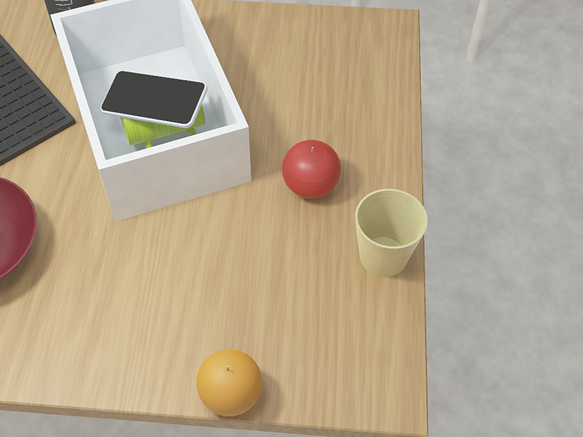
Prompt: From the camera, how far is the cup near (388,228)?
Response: About 111cm.

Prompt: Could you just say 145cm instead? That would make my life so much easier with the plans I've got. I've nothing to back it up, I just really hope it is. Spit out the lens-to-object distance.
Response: Roughly 111cm.

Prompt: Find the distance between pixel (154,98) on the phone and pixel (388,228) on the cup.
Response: About 36cm apart.

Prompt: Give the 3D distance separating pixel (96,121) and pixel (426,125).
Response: That's roughly 128cm.

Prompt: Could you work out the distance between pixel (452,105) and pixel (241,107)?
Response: It comes to 124cm.

